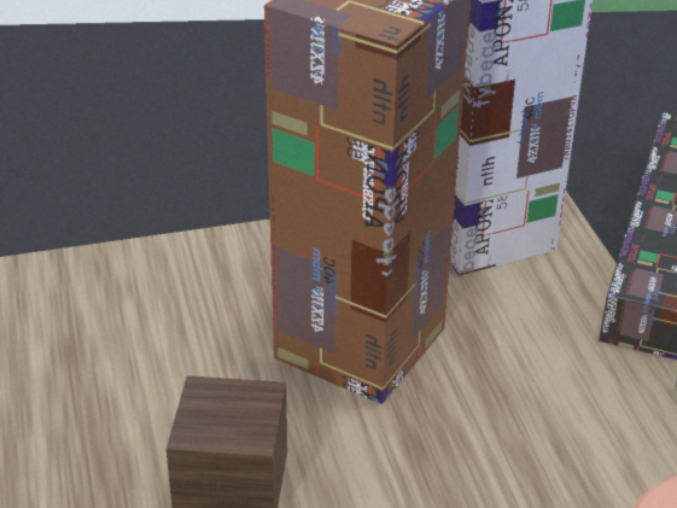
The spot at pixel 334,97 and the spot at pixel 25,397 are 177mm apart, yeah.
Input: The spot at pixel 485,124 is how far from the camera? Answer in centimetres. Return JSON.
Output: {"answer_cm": 50.9}
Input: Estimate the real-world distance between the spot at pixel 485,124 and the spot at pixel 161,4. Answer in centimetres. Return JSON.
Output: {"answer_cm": 153}
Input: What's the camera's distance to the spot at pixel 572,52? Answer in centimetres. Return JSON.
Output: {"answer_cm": 50.4}
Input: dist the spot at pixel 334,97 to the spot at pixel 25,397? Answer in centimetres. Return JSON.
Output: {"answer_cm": 17.7}
